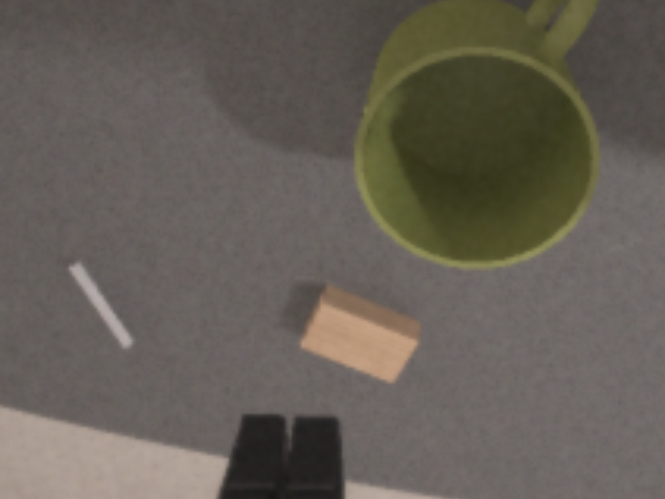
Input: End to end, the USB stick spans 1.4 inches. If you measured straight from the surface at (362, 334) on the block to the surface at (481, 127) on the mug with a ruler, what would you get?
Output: Around 5.2 inches.
